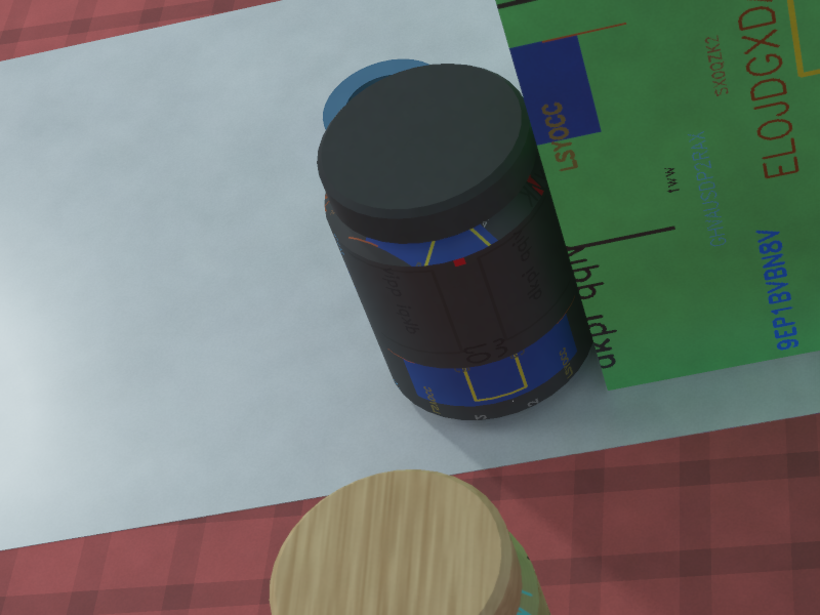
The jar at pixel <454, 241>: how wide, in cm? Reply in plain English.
The jar at pixel <454, 241> has a width of 6.7 centimetres.
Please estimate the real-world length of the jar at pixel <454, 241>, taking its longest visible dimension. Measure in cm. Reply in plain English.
The span of the jar at pixel <454, 241> along its longest direction is 11.7 centimetres.
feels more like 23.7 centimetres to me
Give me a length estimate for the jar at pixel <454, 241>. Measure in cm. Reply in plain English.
Along its longest axis, the jar at pixel <454, 241> measures 11.7 centimetres.
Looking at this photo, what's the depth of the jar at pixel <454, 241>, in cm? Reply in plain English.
Measured from the camera, the jar at pixel <454, 241> is 57.9 centimetres away.
